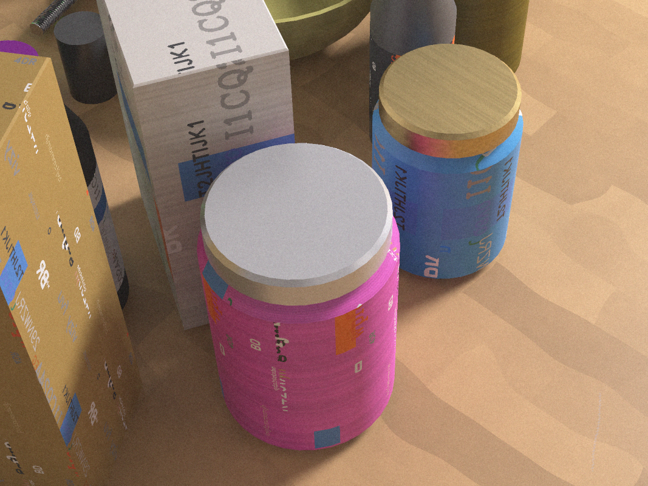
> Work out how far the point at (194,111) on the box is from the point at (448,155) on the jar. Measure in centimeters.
11.7
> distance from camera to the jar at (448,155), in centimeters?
47.7
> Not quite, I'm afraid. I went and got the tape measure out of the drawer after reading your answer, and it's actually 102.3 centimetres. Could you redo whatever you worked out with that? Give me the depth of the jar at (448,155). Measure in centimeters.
102.3
